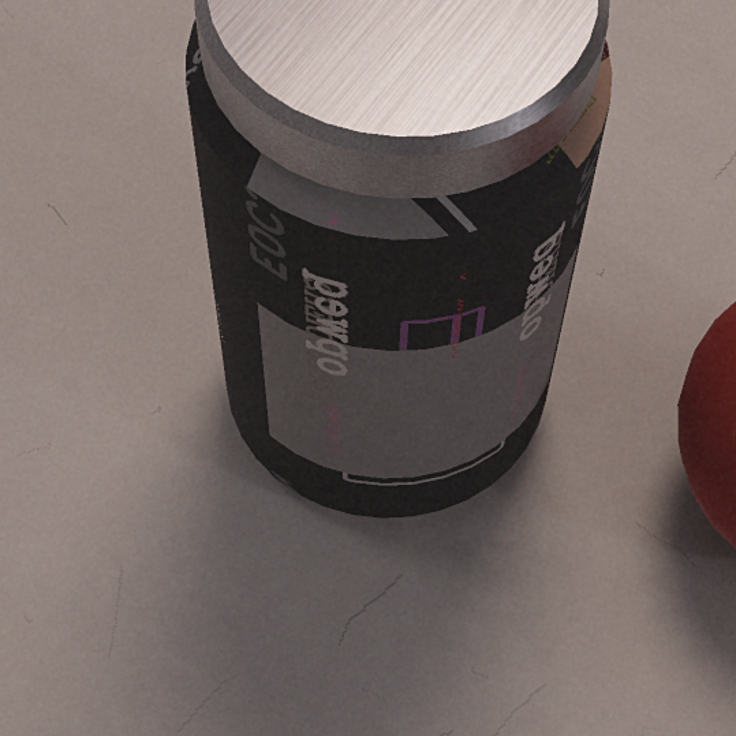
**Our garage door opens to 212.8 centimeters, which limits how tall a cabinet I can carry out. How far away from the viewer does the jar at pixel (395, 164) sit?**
24 centimeters

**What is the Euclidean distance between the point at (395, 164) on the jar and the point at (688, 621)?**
14.4 centimeters

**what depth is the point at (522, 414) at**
33 centimeters

